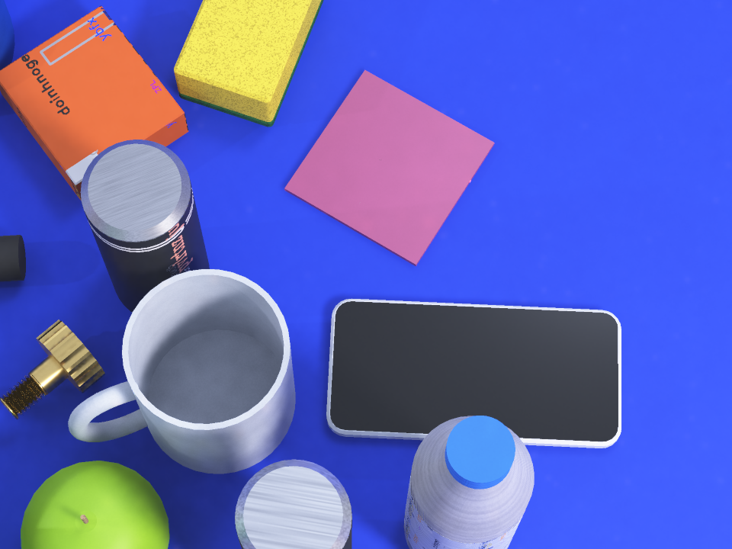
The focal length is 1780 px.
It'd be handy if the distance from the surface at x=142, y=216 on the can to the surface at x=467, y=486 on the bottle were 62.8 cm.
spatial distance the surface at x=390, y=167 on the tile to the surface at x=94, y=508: 26.2 cm.
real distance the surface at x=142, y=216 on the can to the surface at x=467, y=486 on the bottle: 20.5 cm.
